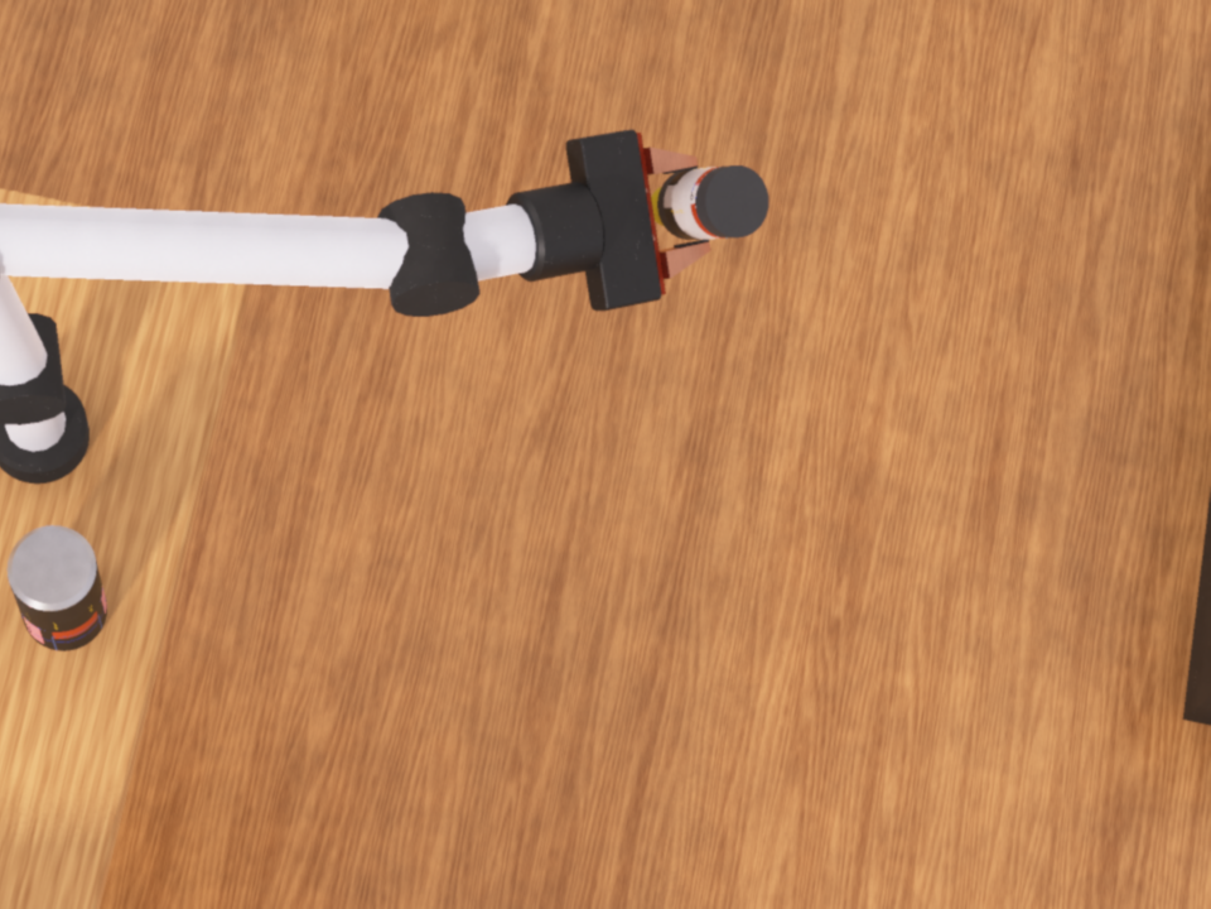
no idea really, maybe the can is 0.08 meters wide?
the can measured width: 0.06 meters.
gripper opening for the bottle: 0.05 meters.
